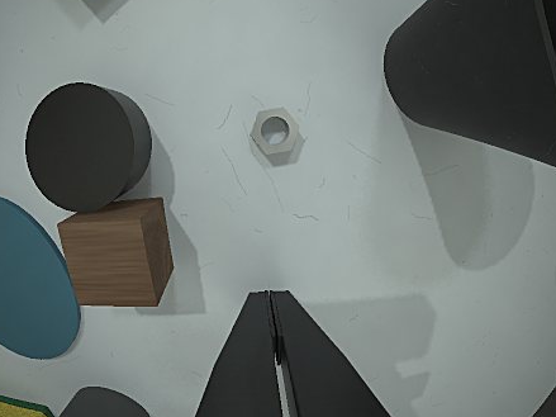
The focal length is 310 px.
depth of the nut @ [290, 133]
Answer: 0.112 metres
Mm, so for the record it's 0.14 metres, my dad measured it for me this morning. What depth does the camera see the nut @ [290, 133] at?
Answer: 0.14 metres
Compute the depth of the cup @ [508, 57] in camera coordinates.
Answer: 0.058 metres
